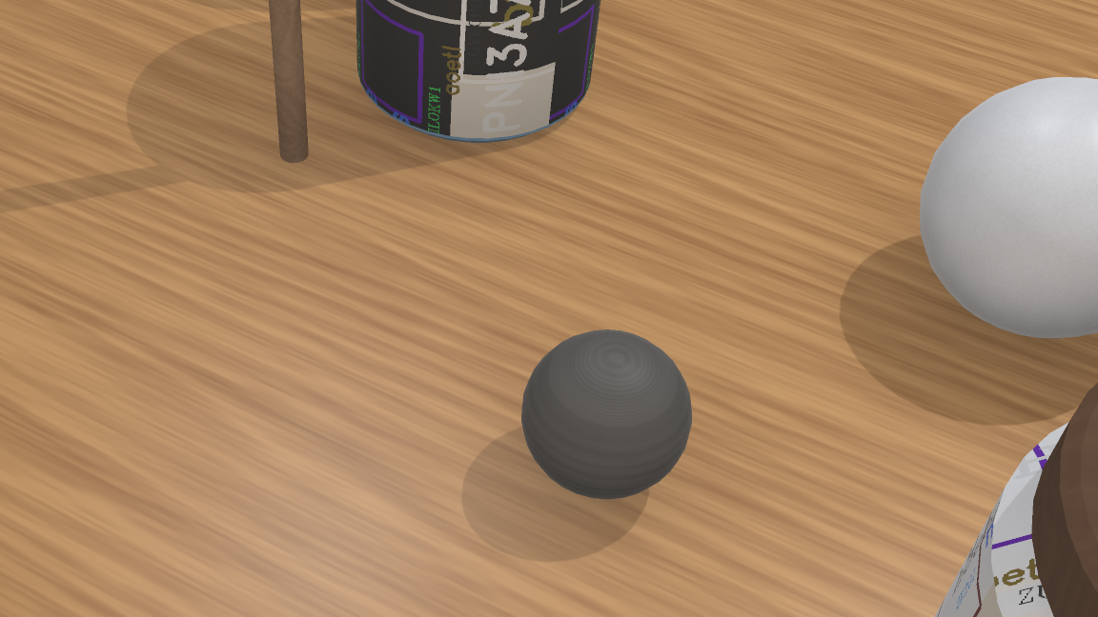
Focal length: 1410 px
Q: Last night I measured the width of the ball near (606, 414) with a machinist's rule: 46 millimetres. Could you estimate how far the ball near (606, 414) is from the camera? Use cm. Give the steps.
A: True size ≈ 4.6 cm (given)
Edges: (546, 354), (666, 474)
Size in pixels = √((666 - 546)² + (474 - 354)²) = 170 px
Distance from the camera = focal length · true size / size in pixels = 1410 · 4.6 / 170 = 38.2 cm
